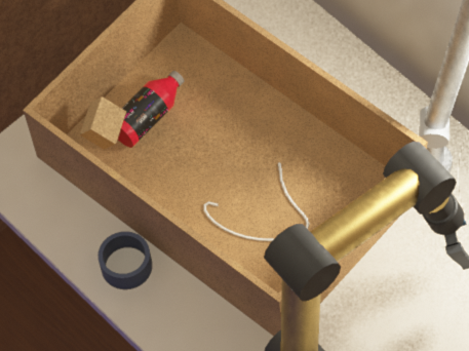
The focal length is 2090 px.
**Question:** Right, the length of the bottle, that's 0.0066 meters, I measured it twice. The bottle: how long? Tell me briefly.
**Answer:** Roughly 0.16 meters. The 0.0066 meters figure must have the wrong number or unit.

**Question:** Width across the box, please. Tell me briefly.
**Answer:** About 0.07 meters.

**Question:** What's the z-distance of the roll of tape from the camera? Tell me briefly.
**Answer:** The roll of tape sits about 3.76 meters away.

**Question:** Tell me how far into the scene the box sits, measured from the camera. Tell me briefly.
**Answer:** Roughly 3.76 meters from the viewpoint.

